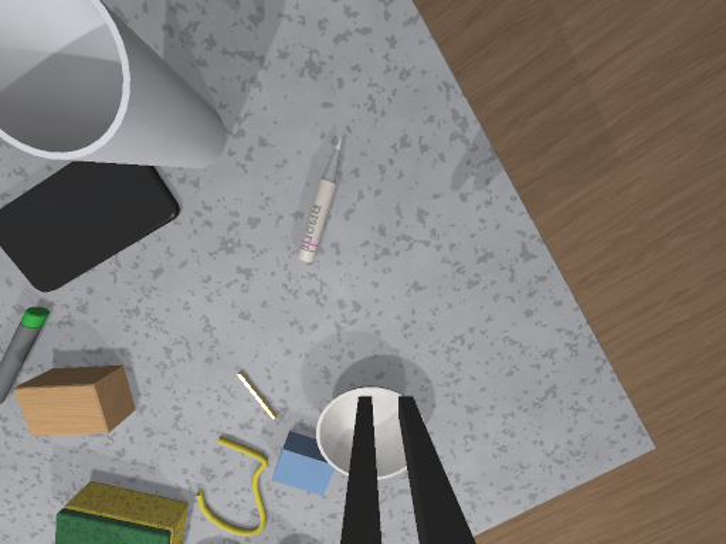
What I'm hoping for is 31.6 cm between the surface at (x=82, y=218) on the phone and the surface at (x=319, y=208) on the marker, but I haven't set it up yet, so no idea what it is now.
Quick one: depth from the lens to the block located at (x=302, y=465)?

around 26.5 cm

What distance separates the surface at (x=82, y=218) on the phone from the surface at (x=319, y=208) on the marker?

around 20 cm

